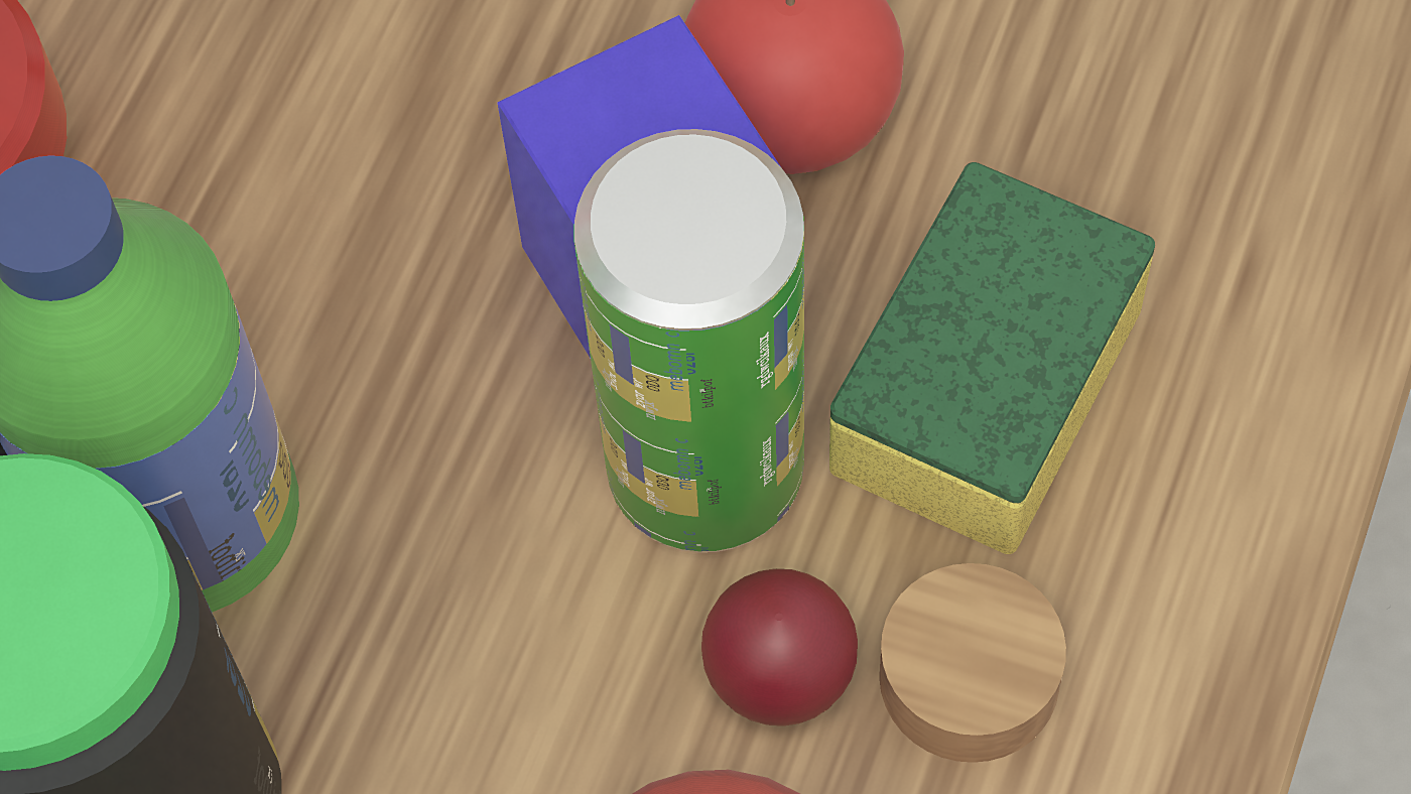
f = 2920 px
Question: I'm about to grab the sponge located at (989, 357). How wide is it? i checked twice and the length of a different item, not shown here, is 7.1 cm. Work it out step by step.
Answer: Depth ≈ 76.7 cm
Opposite edges: (889, 302), (1090, 407)
Size in pixels = √((1090 − 889)² + (407 − 302)²) = 227 px
Physical size = depth × size in pixels ÷ focal length = 76.7 × 227 ÷ 2920 = 6.0 cm
